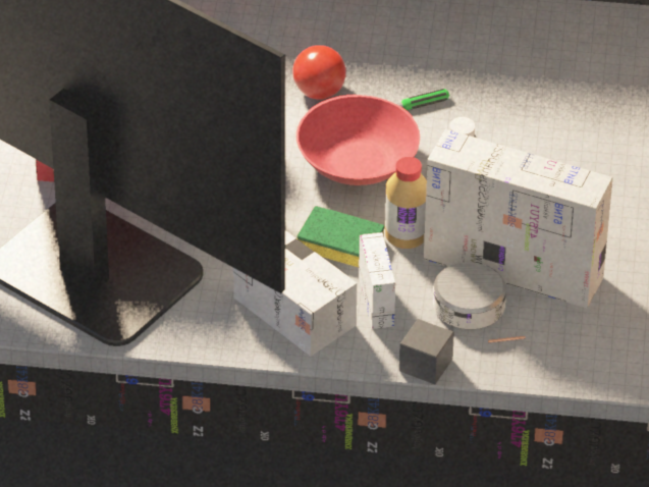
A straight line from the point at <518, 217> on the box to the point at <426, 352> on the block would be 0.7 feet long.
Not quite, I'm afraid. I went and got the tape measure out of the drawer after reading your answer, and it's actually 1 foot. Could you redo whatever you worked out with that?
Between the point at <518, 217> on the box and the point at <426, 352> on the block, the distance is 1 foot.
